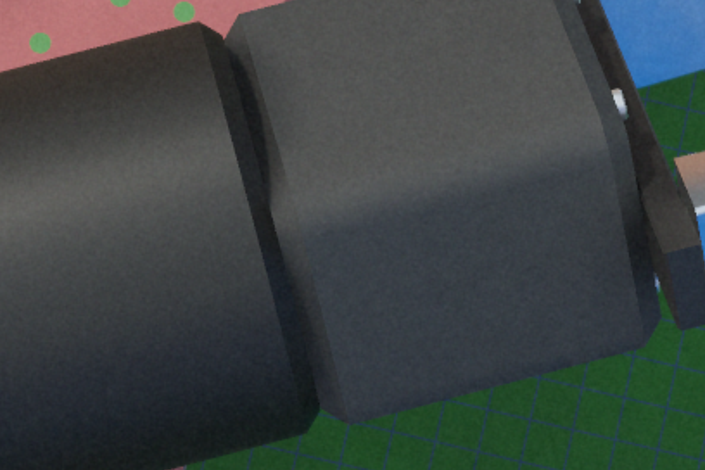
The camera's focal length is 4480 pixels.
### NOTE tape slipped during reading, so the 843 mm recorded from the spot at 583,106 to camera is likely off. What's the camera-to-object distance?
680 mm

